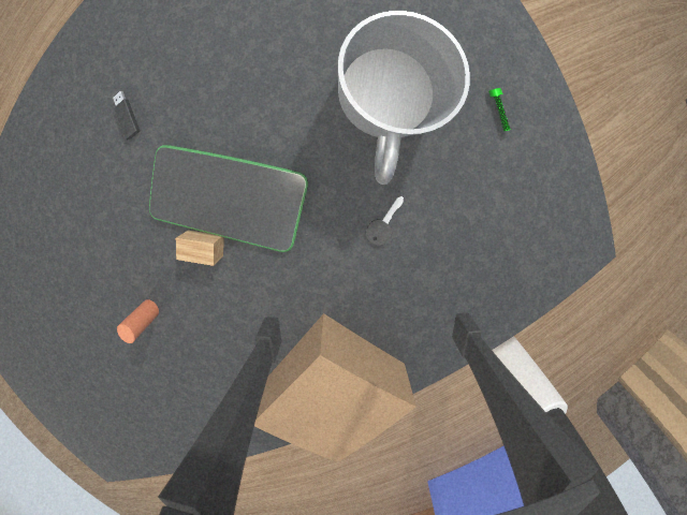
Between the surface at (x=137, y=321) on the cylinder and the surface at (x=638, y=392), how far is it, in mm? 2267 mm
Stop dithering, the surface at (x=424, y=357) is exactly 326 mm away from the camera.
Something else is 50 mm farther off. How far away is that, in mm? That comes to 376 mm.
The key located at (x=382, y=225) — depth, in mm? 269 mm.
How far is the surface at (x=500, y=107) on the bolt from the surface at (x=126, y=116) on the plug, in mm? I get 356 mm.
